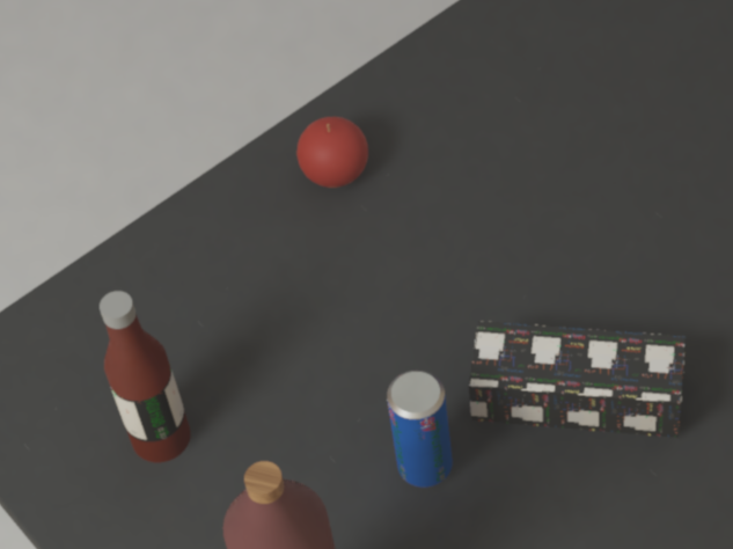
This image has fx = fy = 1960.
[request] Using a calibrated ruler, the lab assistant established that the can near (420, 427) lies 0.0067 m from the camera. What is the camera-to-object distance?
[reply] Roughly 1.8 m. The 0.0067 m figure must have the wrong number or unit.
